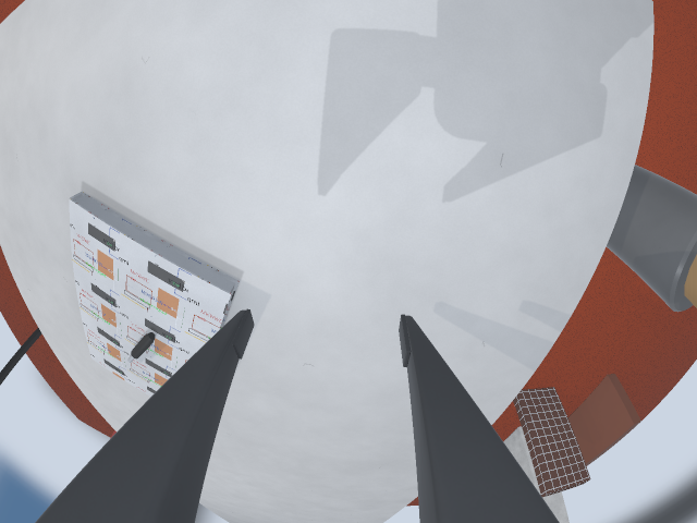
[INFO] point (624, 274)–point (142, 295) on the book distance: 74.8in.
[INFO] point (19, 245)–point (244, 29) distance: 11.5in.
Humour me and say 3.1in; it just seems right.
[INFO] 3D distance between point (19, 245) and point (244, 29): 11.5in.
